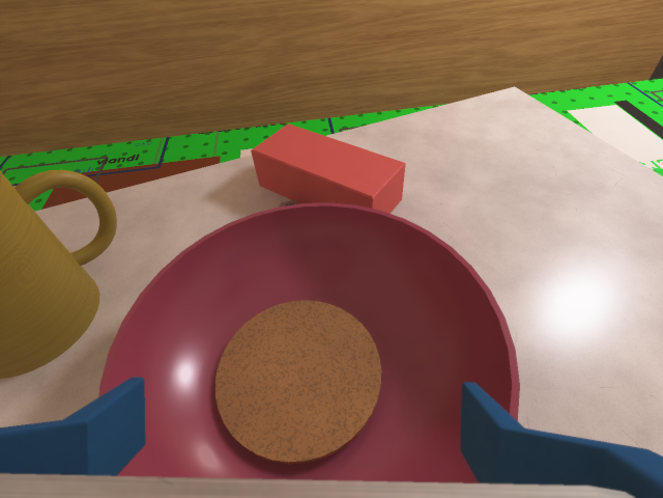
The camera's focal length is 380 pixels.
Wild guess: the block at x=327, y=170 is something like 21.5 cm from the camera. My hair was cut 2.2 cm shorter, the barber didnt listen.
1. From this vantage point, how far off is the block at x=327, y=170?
26.8 cm.
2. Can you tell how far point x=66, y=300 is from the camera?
21.7 cm.
